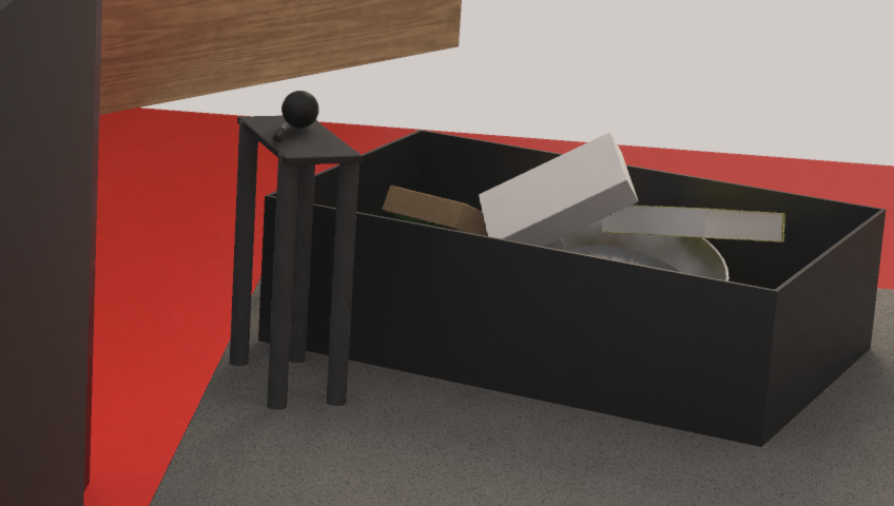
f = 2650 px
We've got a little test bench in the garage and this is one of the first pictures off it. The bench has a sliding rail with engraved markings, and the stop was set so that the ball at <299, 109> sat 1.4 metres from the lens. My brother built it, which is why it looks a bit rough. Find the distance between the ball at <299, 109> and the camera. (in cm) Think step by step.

Distance from the camera = 140.0 cm (from the question)
Answer: 140.0 cm
